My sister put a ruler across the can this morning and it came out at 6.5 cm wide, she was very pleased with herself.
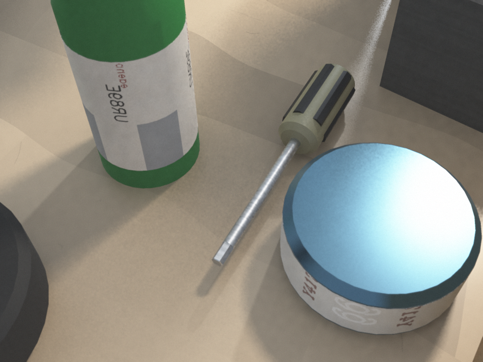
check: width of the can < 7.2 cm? Yes
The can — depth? 19.5 cm
